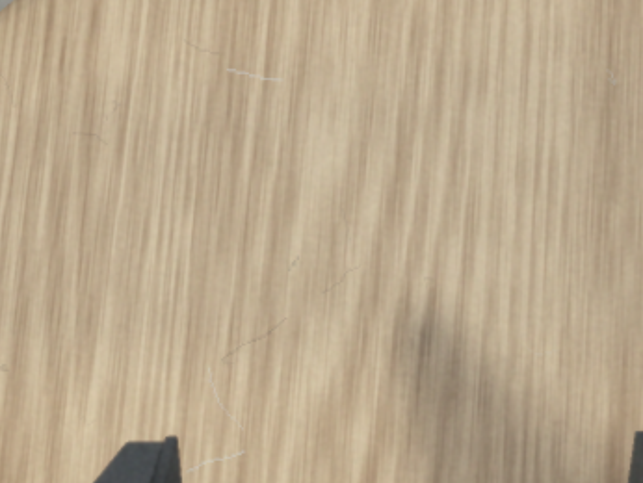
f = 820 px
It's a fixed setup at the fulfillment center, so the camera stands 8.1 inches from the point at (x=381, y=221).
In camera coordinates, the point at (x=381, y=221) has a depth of 8.1 inches.
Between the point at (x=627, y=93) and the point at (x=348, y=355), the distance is 3.8 inches.
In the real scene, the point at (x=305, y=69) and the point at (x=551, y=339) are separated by 3.6 inches, point to point.
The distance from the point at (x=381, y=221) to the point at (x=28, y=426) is 4.1 inches.
